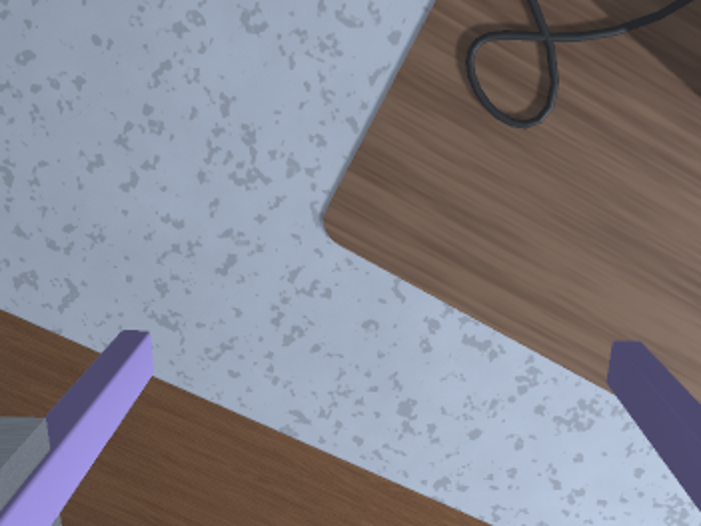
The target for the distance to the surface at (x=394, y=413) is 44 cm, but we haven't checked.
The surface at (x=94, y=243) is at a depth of 45 cm.
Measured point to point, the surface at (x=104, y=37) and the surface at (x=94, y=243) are 13 cm apart.
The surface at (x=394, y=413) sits 46 cm from the camera.
